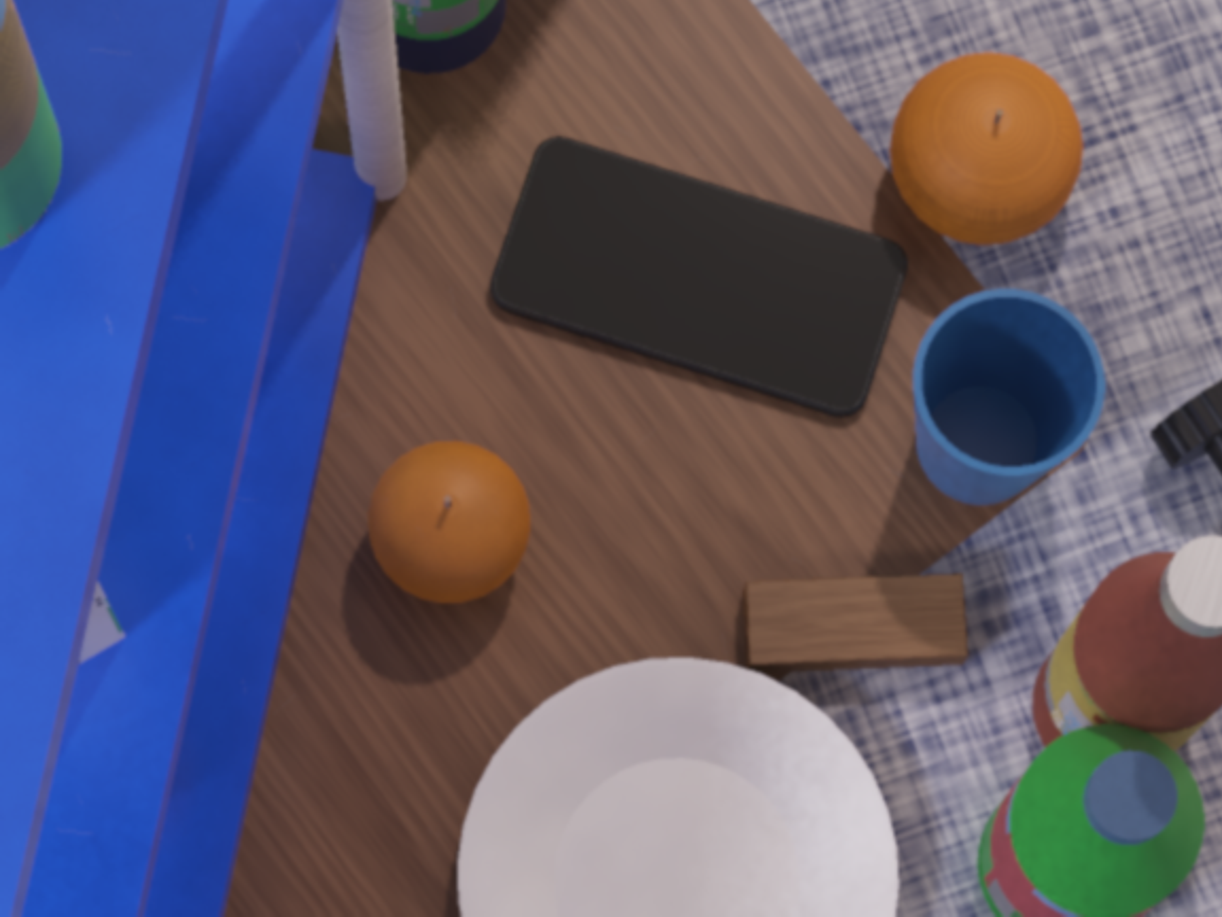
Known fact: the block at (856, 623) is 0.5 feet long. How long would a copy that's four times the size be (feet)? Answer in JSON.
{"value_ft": 2}
